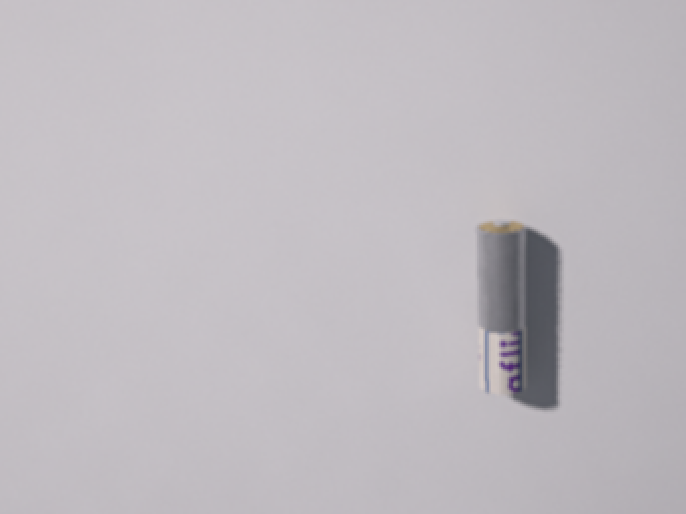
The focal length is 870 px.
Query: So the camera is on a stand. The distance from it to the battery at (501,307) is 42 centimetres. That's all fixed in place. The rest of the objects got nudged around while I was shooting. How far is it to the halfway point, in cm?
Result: 21 centimetres
